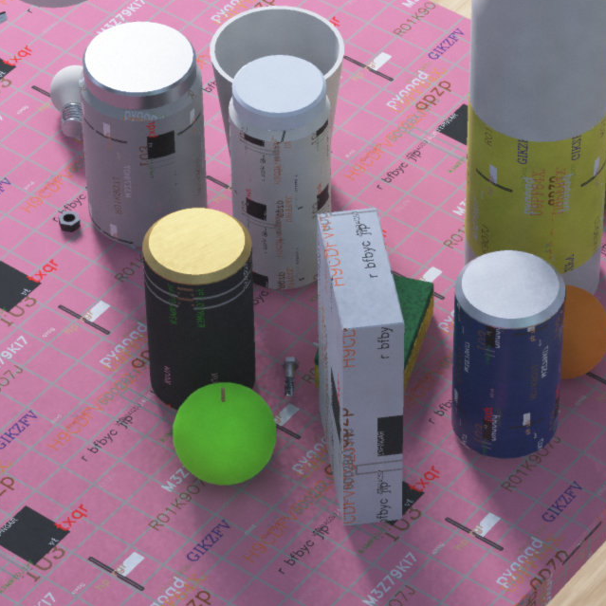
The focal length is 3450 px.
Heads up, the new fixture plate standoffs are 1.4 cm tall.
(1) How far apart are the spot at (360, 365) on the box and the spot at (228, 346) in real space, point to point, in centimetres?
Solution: About 15 cm
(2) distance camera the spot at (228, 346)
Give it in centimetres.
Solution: About 210 cm
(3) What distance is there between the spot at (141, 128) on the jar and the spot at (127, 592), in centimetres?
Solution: About 31 cm
